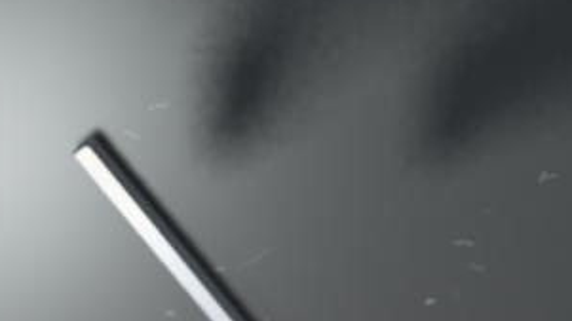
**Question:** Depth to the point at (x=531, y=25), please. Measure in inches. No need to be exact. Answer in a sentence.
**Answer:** The point at (x=531, y=25) sits about 7 inches away.

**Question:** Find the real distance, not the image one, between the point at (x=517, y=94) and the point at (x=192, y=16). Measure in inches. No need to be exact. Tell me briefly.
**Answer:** ~3 inches

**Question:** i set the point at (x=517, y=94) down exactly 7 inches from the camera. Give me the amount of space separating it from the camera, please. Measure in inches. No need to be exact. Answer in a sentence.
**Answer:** It's 7 inches, as stated.

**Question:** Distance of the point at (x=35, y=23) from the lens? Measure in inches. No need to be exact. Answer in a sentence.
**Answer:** The camera is 6 inches from the point at (x=35, y=23).

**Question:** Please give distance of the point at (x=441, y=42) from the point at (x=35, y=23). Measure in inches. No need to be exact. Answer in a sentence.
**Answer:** It comes to 3 inches.

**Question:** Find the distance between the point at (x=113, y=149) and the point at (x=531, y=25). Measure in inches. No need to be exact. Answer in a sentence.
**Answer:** It comes to 3 inches.

